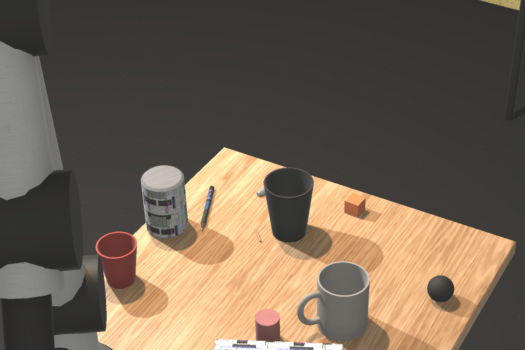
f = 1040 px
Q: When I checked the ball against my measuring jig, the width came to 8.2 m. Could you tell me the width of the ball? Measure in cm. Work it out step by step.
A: 8.2 m can't be right, so I'll go by the picture.
Distance ~ 164.9 cm
Edge pixels: (428, 282), (452, 294)
Size in pixels = sqrt((452 - 428)**2 + (294 - 282)**2) = 27 px
Physical size = distance * size in pixels / focal length = 164.9 * 27 / 1040 = 4.3 cm
